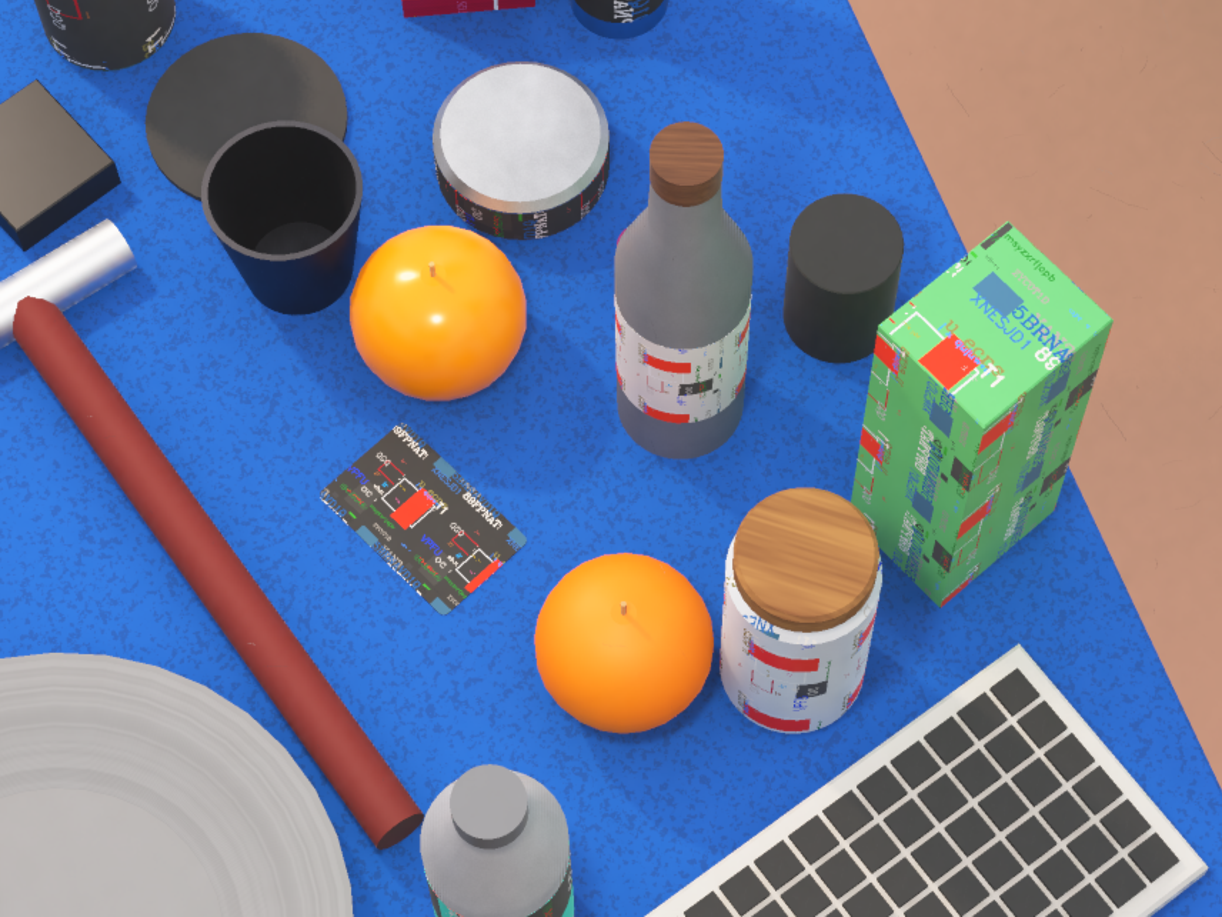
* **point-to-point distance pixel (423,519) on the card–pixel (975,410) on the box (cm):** 30.7
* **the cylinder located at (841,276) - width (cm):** 5
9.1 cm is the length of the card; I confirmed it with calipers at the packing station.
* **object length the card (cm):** 9.1
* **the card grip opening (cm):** 5.8
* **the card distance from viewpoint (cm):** 146.3
